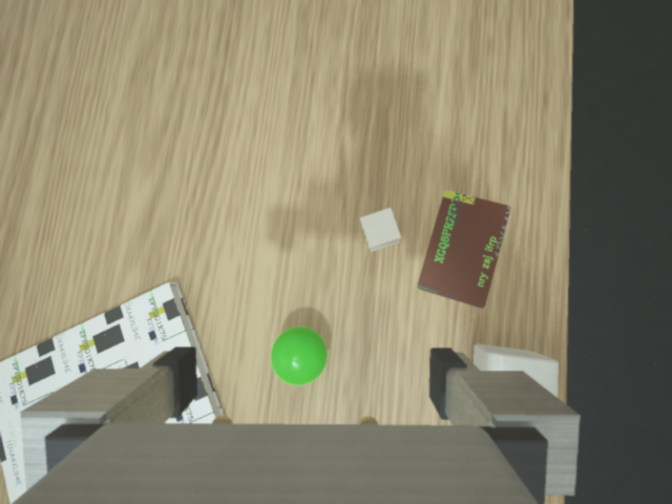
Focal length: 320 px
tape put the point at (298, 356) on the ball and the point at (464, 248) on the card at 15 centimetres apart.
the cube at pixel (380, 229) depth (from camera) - 23.7 centimetres
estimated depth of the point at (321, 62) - 28.8 centimetres
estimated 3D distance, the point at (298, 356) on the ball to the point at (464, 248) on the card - 15 centimetres
